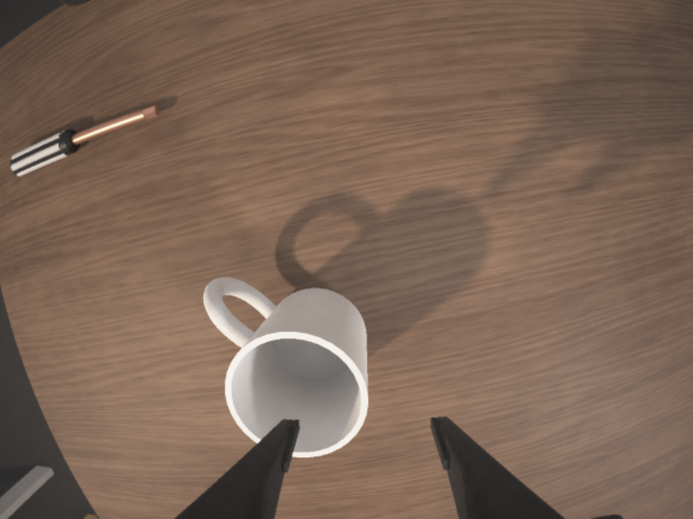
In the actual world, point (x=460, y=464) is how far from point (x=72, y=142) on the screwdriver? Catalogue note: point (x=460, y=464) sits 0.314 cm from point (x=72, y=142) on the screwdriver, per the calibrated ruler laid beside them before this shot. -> That 0.314 cm doesn't fit this picture. I'd estimate 0.314 m.
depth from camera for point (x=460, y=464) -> 0.095 m.
